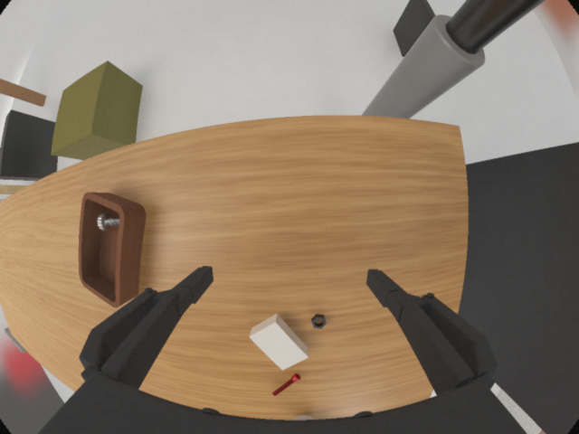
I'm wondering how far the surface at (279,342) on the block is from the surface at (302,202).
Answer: 13.2 cm
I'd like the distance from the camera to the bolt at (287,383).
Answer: 19.7 cm
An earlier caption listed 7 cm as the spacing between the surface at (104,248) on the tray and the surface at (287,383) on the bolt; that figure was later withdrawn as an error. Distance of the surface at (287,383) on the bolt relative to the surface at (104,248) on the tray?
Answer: 26.8 cm
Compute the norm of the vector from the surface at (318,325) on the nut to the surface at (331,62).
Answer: 122.3 cm
